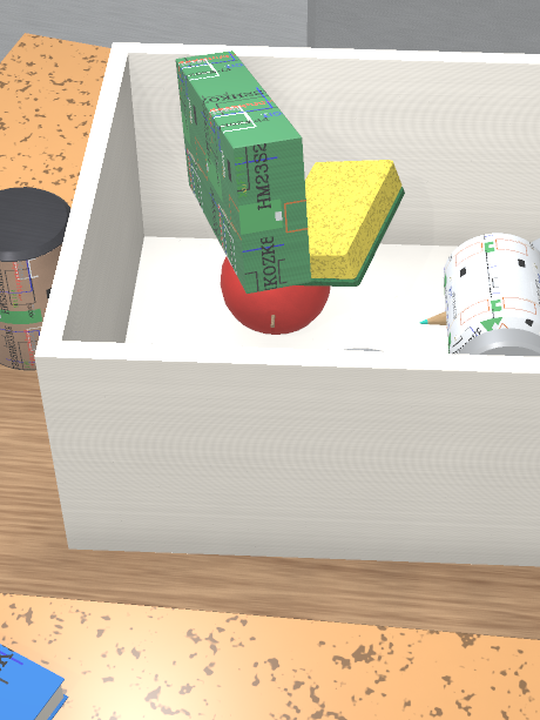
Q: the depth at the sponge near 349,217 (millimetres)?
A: 850 millimetres
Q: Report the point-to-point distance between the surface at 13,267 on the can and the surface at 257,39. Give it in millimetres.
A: 1308 millimetres
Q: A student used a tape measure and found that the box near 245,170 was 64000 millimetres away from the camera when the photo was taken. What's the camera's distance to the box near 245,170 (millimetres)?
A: About 750 millimetres, going by the photo. Is 64000 millimetres a typo?
